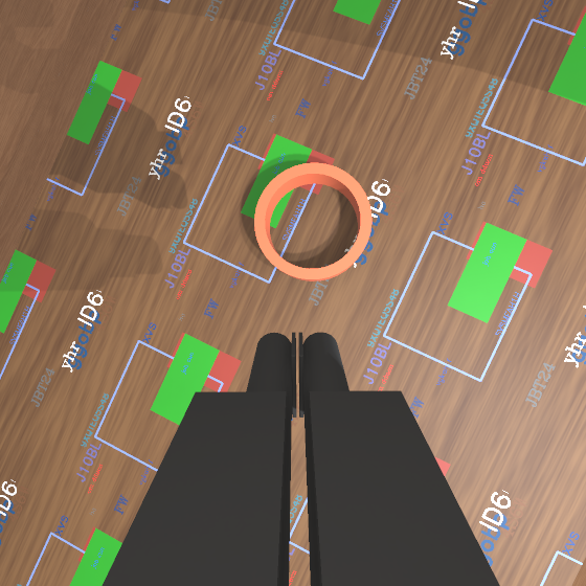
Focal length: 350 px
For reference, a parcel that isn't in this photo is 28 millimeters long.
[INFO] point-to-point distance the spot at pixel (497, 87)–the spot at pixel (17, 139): 1685 millimeters
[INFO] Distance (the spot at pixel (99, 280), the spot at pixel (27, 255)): 76 millimeters
